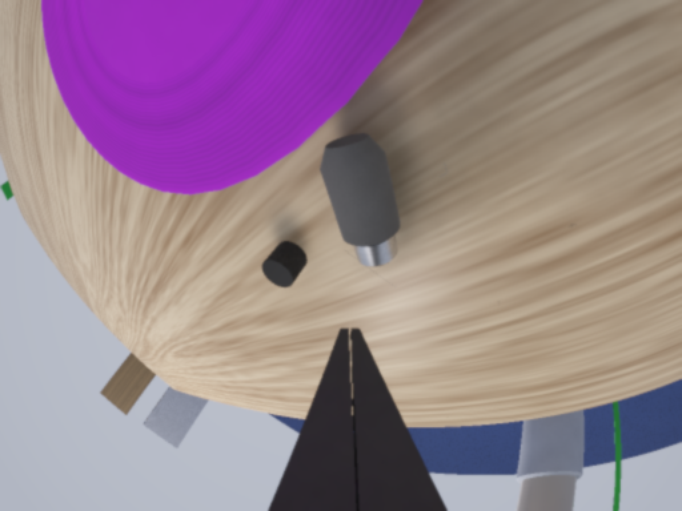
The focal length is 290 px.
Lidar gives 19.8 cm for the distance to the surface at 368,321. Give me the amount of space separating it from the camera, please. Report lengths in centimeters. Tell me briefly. That's given as 19.8 cm.
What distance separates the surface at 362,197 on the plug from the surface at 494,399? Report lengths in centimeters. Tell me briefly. 21.6 cm
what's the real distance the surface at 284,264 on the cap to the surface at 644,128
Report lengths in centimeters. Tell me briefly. 18.9 cm
